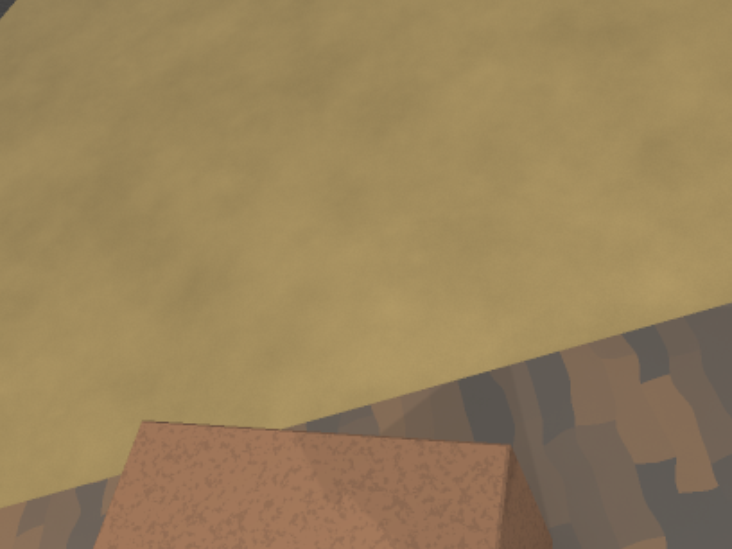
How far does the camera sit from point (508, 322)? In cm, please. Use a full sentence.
Point (508, 322) is at a depth of 30.3 centimetres.
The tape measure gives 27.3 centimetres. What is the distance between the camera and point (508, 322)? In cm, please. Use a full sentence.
The distance between the lens and point (508, 322) is 27.3 centimetres.
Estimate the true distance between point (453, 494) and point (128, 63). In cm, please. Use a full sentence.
A straight line from point (453, 494) to point (128, 63) would be 37.3 centimetres long.
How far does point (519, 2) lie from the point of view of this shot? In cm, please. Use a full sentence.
Point (519, 2) is at a depth of 37.3 centimetres.
